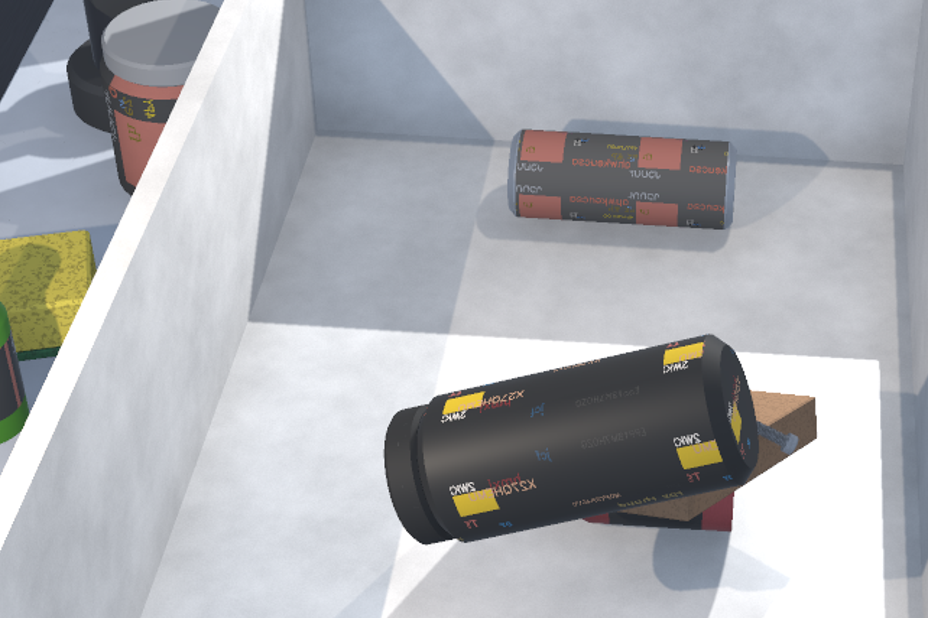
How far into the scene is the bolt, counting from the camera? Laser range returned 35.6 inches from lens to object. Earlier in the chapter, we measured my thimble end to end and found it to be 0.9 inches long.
35.6 inches
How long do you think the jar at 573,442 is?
roughly 6.1 inches
